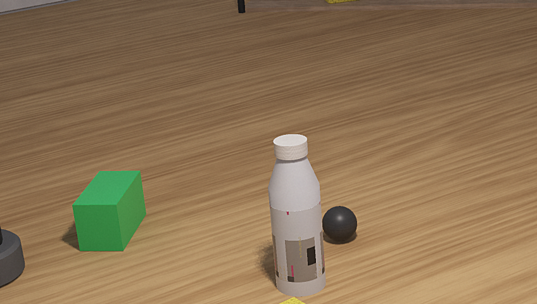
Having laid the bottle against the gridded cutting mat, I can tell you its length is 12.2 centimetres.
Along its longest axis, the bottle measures 12.2 centimetres.
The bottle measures 3.7 centimetres across.
